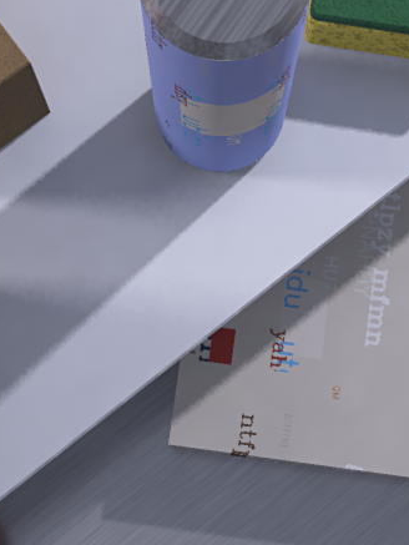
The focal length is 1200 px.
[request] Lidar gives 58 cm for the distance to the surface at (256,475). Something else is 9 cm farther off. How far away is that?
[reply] That comes to 67 cm.
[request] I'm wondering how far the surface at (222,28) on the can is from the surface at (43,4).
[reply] A string stretched from the surface at (222,28) on the can to the surface at (43,4) would measure 16.4 cm.
